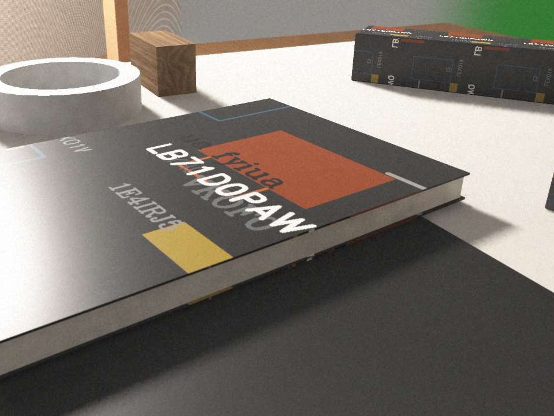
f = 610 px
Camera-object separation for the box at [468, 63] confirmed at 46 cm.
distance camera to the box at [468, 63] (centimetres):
46
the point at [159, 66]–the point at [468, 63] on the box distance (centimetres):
22.8
